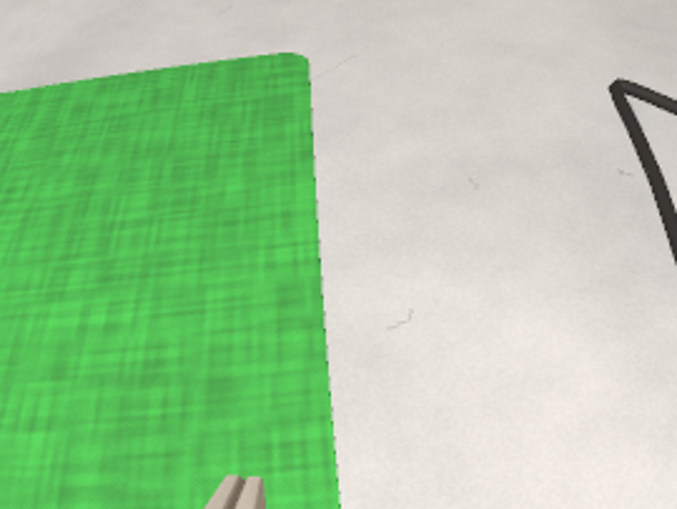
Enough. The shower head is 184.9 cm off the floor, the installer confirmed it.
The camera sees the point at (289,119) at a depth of 20 cm.
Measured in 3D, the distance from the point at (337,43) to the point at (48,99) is 8.9 cm.
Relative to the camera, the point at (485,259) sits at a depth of 15.7 cm.
